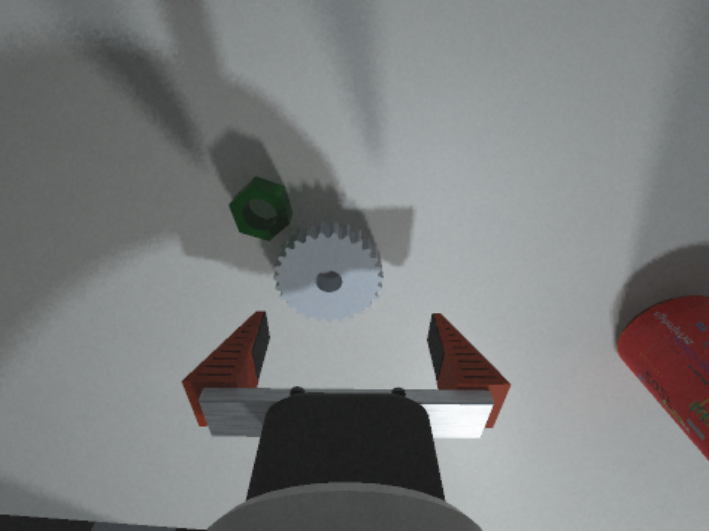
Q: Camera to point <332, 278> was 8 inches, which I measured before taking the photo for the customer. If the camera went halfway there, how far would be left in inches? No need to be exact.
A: 4 inches
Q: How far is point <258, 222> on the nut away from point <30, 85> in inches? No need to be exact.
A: 4 inches
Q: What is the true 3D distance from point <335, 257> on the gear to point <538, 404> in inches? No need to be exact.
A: 8 inches
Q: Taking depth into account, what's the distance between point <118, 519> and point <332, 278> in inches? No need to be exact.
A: 15 inches
